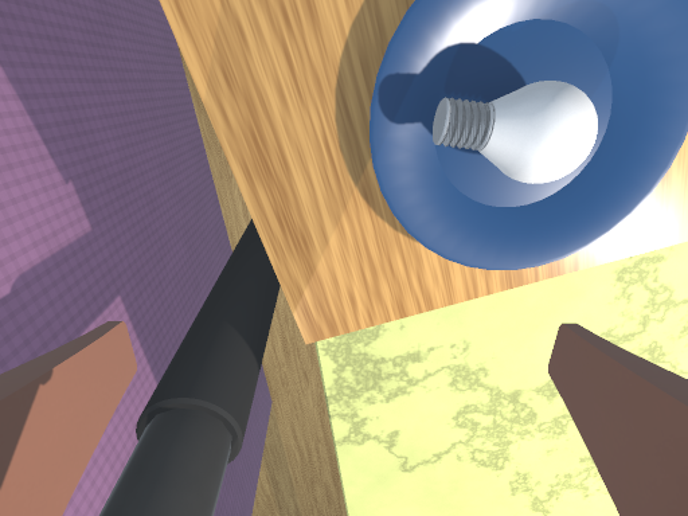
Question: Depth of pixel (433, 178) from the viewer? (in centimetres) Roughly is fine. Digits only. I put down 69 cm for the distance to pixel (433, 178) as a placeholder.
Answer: 26

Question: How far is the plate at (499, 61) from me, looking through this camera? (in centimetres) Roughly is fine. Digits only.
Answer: 23

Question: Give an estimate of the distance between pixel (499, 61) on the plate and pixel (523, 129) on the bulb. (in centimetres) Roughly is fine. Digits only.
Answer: 6

